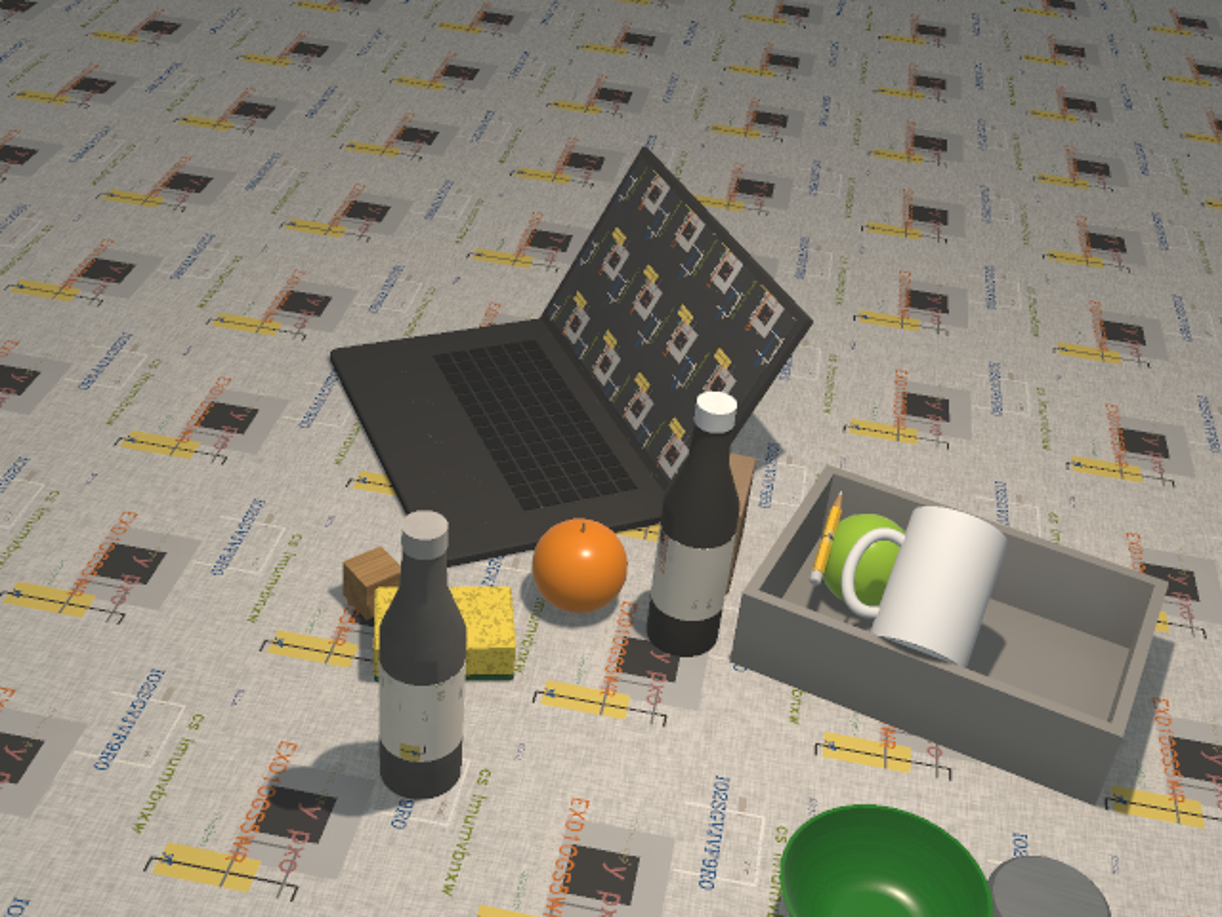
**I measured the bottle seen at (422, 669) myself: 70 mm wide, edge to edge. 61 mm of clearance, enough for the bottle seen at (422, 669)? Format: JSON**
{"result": false}

